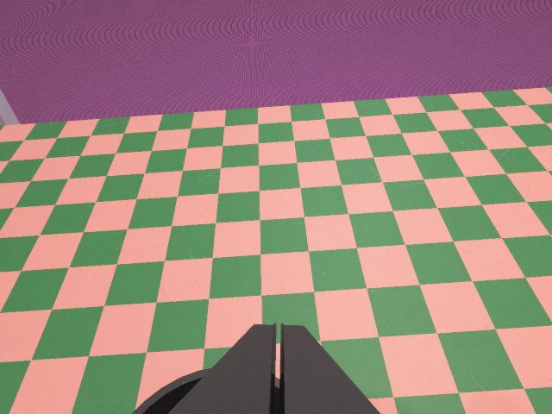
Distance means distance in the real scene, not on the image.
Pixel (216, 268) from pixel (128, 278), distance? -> 69 millimeters.
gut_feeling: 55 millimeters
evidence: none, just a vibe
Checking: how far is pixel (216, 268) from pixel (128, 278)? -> 69 millimeters.
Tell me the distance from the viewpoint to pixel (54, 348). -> 274 millimeters.
